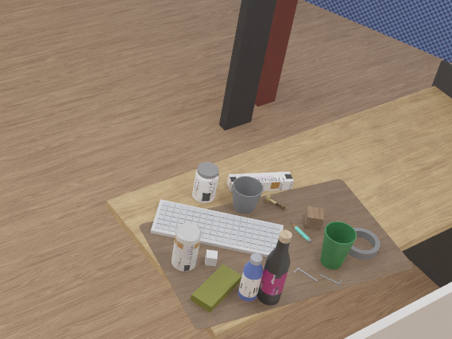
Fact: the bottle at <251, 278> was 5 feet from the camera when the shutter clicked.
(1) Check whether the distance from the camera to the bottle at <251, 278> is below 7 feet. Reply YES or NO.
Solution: YES
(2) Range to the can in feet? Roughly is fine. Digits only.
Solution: 5
